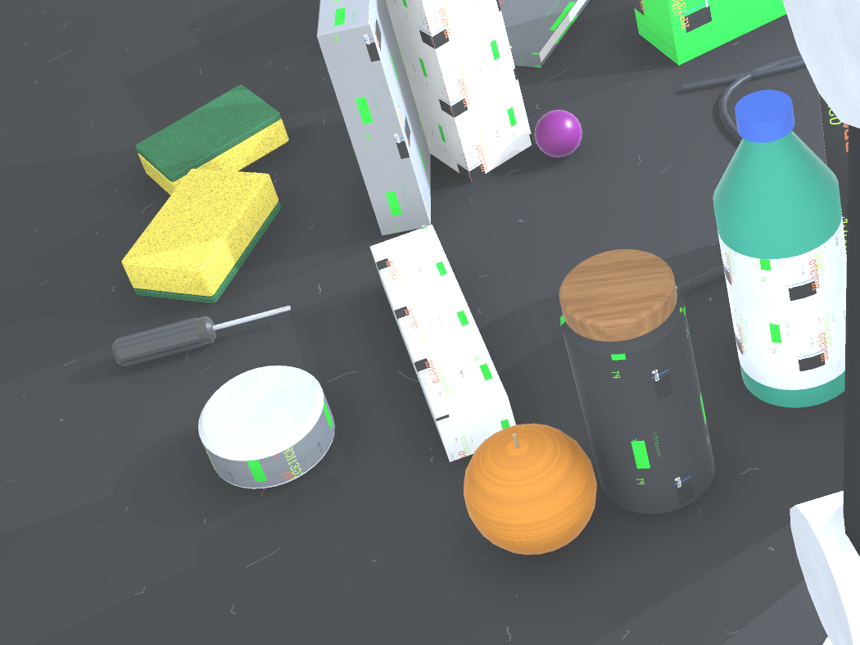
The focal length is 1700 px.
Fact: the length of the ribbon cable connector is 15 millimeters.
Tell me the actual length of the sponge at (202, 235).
122 millimeters
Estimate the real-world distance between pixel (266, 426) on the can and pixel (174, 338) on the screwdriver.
153 millimeters
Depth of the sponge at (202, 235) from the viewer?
1259 millimeters
